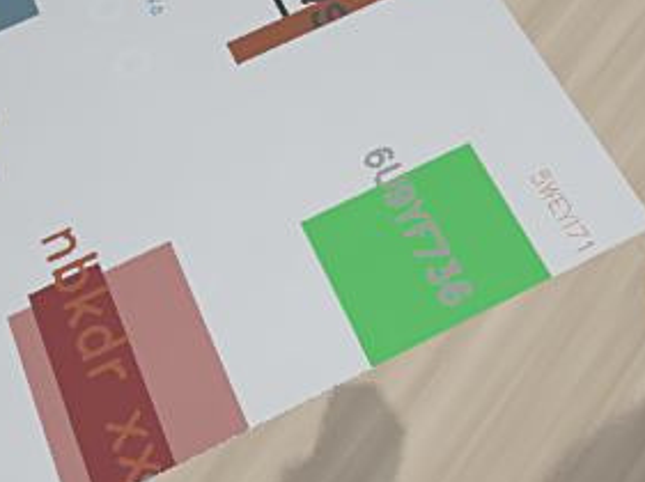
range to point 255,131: 0.198 metres
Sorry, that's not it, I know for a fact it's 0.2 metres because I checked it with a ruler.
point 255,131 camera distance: 0.2 metres
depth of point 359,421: 0.163 metres
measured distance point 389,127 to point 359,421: 0.063 metres
